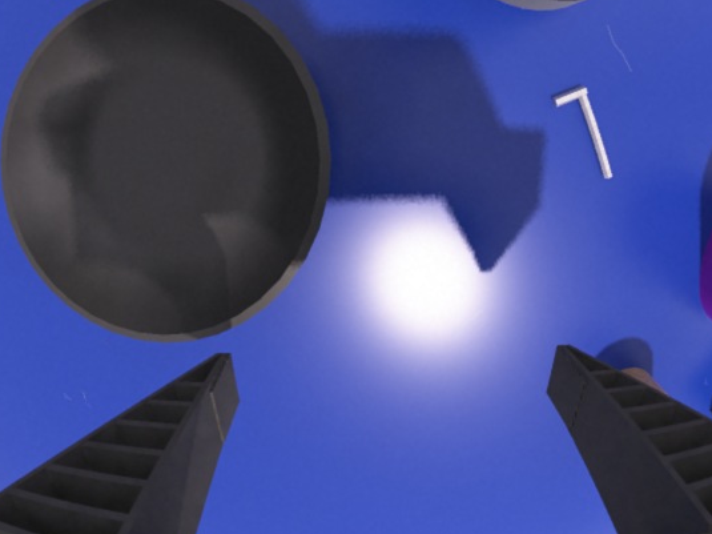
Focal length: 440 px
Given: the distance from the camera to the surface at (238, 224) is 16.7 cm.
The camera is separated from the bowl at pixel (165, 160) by 15.9 cm.
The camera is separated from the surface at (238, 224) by 16.7 cm.
